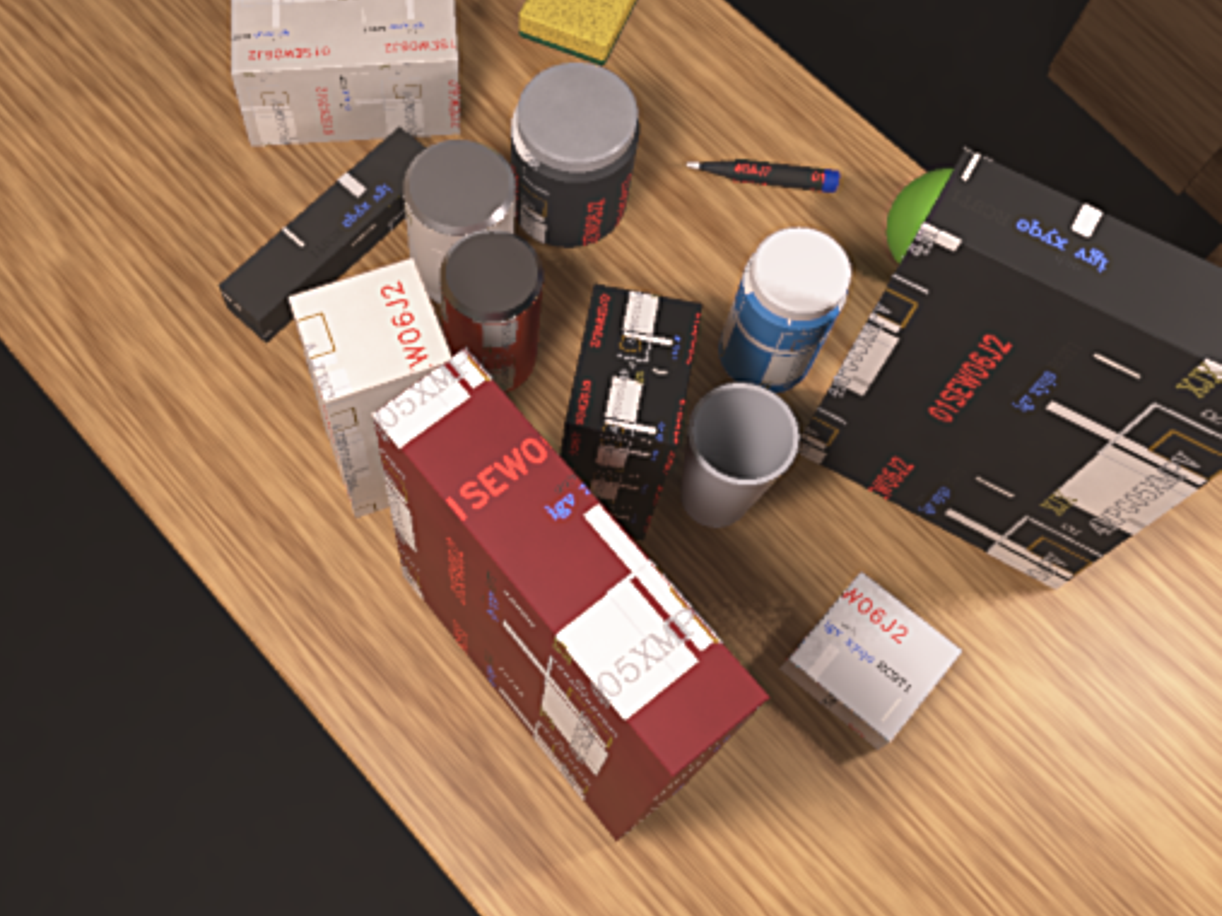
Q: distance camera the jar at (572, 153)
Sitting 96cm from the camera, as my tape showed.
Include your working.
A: Distance from the camera ≈ 96.0 cm (given)
Answer: 96.0 cm
